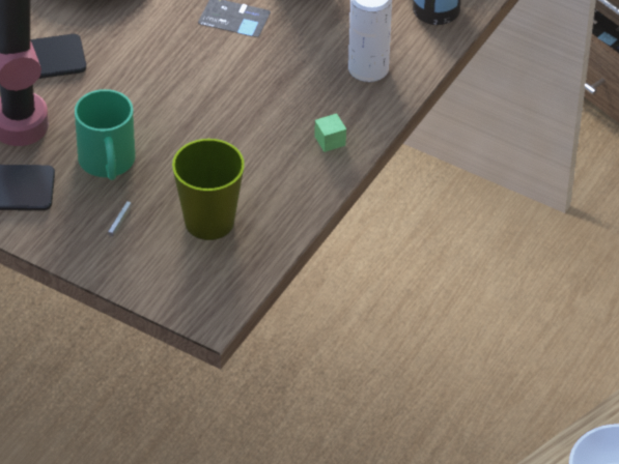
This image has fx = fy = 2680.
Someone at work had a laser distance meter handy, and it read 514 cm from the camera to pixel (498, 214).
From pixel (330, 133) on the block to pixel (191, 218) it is 28 cm.
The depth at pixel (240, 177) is 392 cm.
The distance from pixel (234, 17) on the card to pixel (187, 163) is 43 cm.
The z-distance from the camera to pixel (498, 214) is 514 cm.
